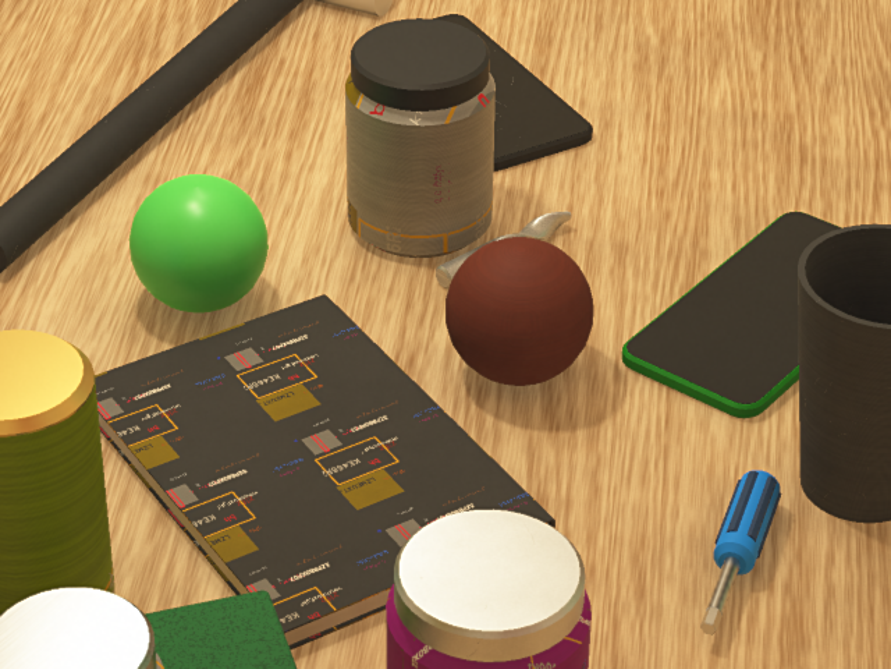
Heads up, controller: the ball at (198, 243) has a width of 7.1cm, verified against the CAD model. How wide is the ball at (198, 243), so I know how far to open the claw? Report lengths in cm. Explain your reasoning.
Actual size ≈ 7.1 cm (given)
So the width is 7.1 cm.
